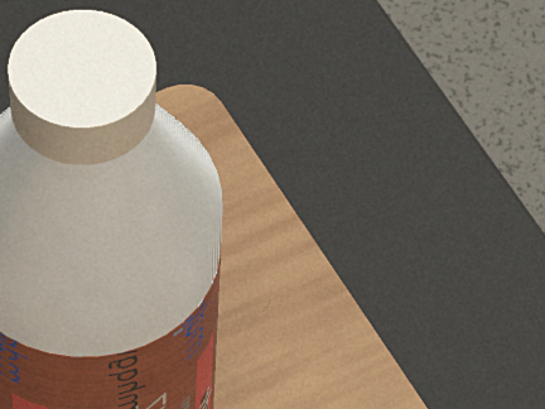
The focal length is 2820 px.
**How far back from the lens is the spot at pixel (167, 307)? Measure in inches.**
approximately 23.7 inches

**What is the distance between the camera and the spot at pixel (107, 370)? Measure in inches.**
approximately 24.1 inches

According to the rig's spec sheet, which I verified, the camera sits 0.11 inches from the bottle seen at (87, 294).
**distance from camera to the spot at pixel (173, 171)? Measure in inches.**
approximately 23.4 inches

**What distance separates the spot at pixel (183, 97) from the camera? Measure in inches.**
approximately 30.1 inches

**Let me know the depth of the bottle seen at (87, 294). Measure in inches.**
That 0.11 inches doesn't fit this picture. I'd estimate 23.3 inches.

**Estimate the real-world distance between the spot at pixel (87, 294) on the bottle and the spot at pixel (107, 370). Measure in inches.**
approximately 1.1 inches

